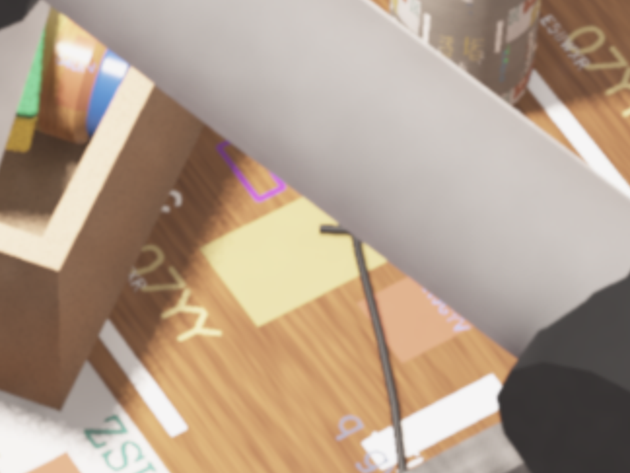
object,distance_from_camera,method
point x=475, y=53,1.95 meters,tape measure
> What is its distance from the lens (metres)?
1.95 meters.
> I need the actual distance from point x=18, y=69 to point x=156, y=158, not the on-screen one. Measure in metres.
0.43 meters.
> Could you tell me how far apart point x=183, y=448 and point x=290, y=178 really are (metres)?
0.51 meters.
